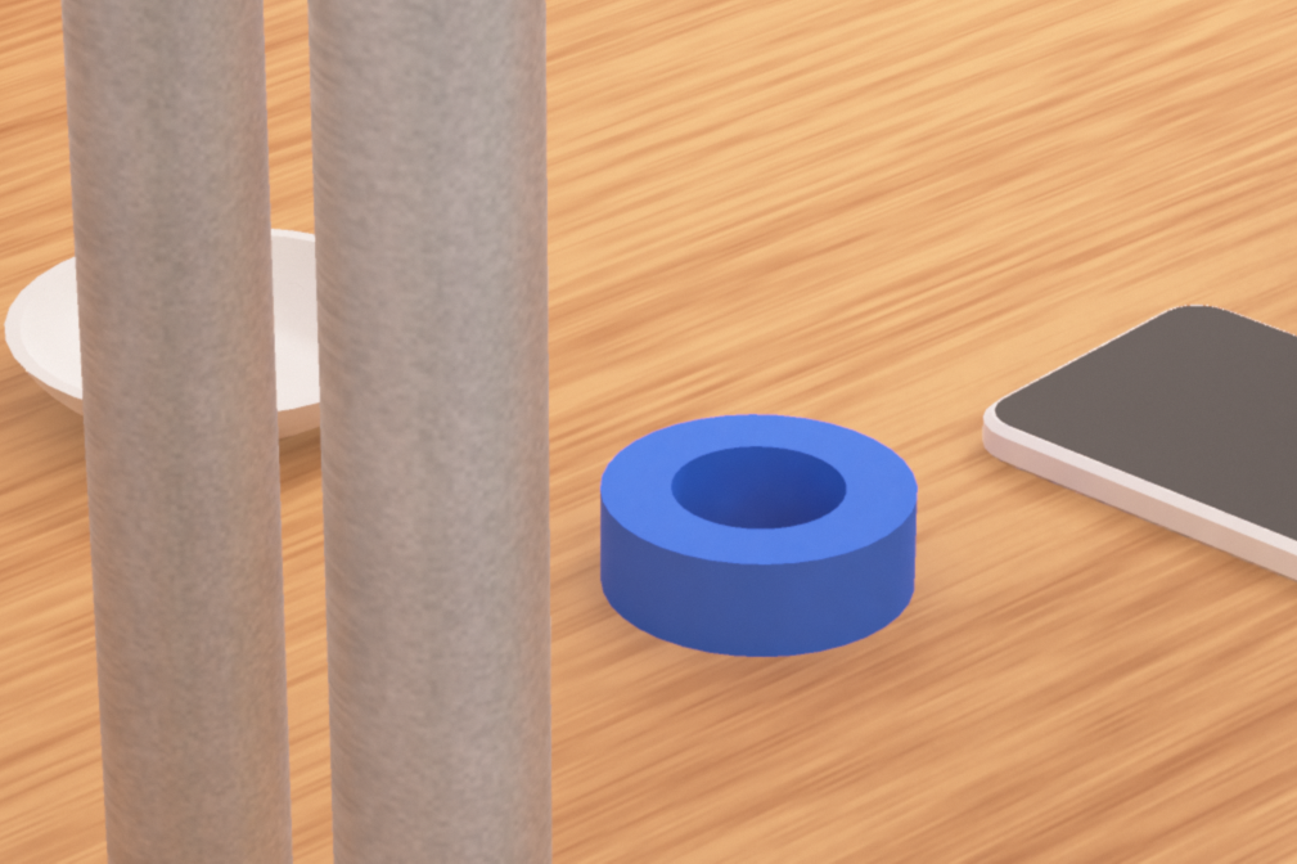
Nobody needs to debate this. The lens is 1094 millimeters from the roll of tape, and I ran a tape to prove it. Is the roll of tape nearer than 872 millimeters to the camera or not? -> no
